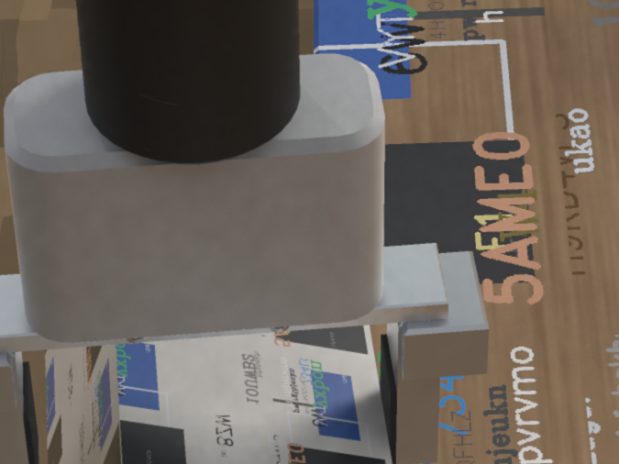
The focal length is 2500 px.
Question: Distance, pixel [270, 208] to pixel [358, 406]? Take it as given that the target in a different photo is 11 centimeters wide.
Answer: Looks like 9 centimeters.

